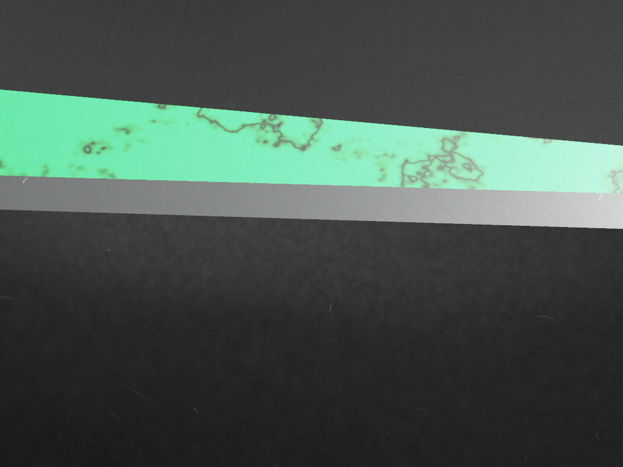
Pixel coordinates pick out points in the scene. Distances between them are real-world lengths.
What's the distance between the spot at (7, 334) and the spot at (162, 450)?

4.7 centimetres.

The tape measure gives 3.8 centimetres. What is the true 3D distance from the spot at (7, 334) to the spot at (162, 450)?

3.8 centimetres.

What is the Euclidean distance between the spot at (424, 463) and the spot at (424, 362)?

2.9 centimetres.

